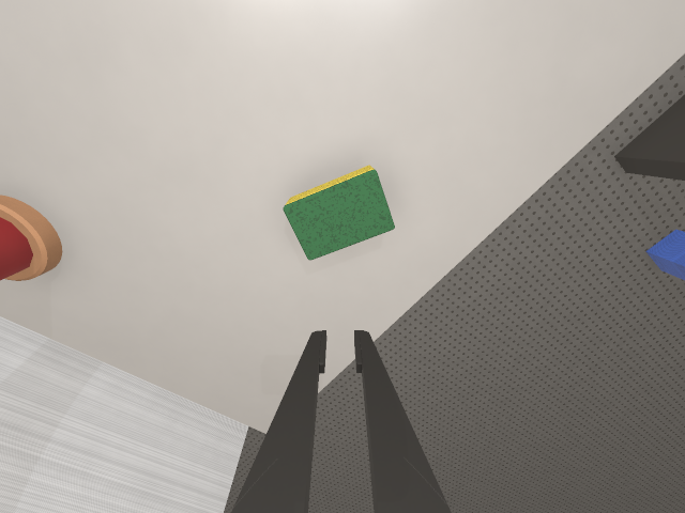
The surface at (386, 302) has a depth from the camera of 0.337 metres.
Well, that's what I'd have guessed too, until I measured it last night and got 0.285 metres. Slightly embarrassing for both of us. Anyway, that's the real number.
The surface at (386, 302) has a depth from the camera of 0.285 metres.
